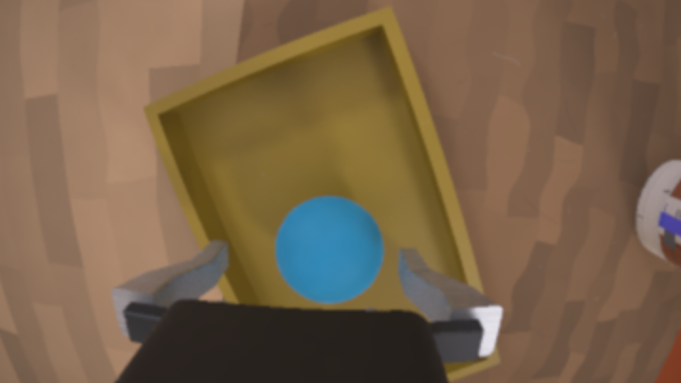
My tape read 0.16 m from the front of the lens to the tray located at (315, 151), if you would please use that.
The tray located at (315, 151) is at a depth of 0.16 m.
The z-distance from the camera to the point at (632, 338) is 0.18 m.
